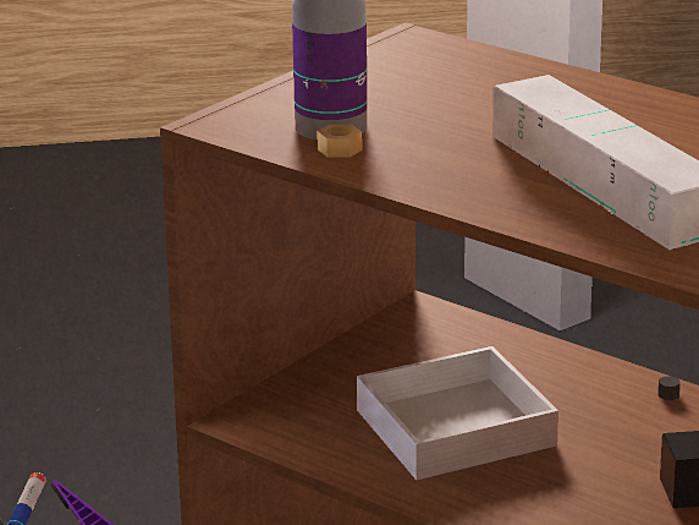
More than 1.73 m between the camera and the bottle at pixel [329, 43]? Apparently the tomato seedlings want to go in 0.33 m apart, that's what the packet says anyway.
nope
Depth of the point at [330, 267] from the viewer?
1.59 m
